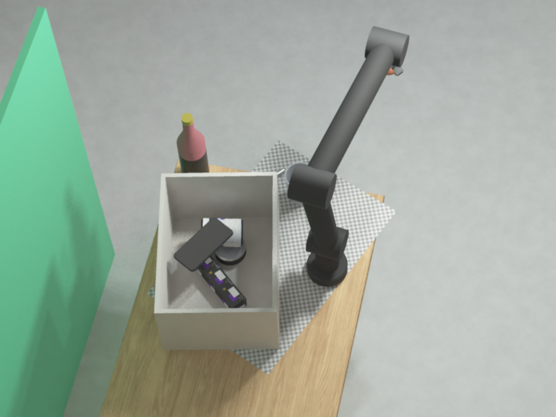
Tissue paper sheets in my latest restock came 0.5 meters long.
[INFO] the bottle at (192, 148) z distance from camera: 3.6 meters
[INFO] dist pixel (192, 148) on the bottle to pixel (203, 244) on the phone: 0.3 meters
